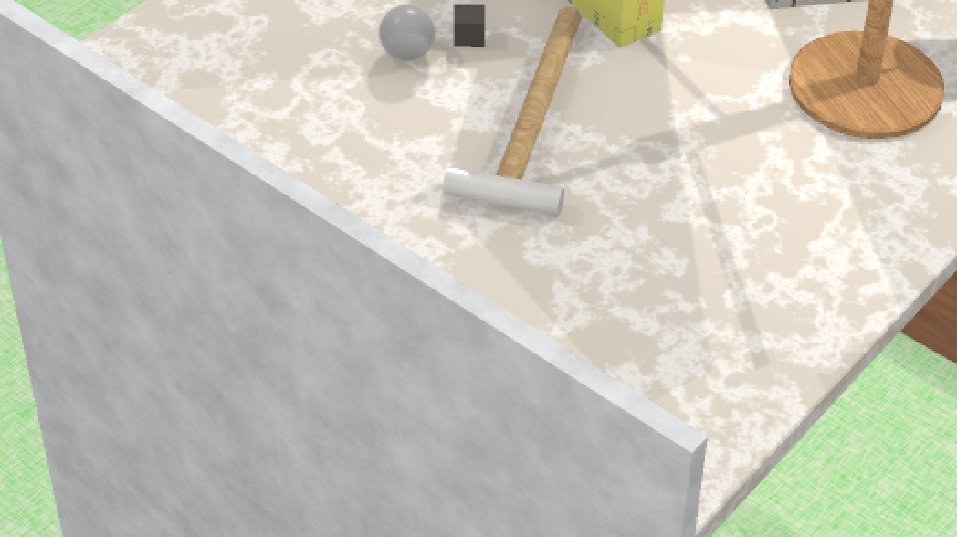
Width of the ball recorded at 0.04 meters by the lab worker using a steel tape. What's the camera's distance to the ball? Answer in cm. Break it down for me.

Actual size = 4.0 cm (from the question)
Edge pixels: (378, 31), (433, 31)
Size in pixels = 433 - 378 = 55 px
Focal length ~ 2040 px
Depth = focal length * actual size / size in pixels = 2040 * 4.0 / 55 = 148.4 cm
